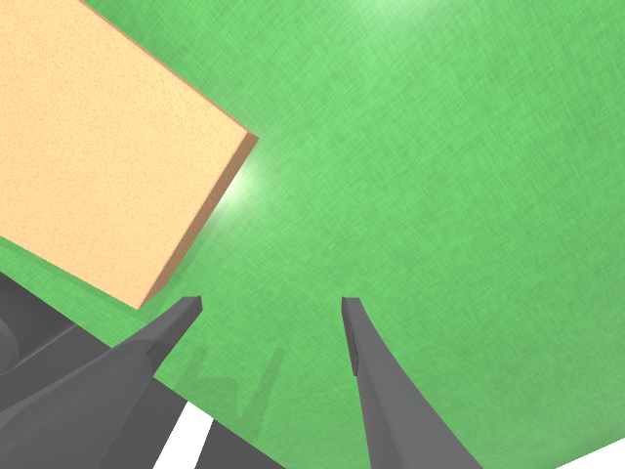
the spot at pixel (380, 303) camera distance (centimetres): 20.7
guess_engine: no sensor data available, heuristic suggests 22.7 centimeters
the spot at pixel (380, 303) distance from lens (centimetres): 20.7
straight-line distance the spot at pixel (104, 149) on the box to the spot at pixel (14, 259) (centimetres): 15.9
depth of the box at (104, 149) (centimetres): 13.3
